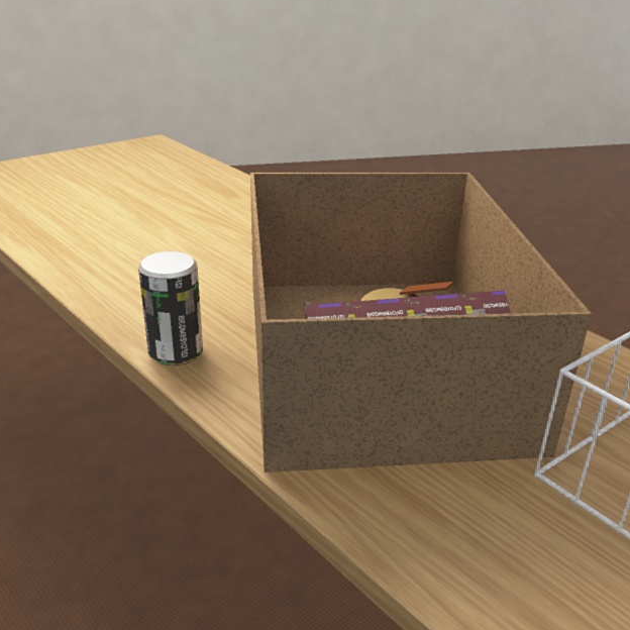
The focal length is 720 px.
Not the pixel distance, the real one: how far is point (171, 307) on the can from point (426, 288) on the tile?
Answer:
32.8 centimetres
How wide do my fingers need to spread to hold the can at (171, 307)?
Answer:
6.3 centimetres
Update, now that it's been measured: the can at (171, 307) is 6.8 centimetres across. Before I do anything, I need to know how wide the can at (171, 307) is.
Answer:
6.8 centimetres
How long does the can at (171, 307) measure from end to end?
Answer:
14.4 centimetres
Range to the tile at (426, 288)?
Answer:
101.9 centimetres
